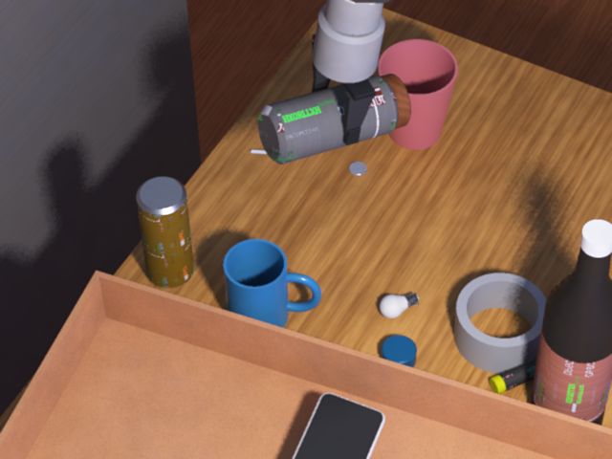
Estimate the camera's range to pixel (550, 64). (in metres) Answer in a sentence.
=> In camera coordinates, pixel (550, 64) has a depth of 3.38 m.
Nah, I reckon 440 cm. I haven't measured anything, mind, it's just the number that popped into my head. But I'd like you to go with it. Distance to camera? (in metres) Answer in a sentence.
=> Measured from the camera, pixel (550, 64) is 3.38 m away.
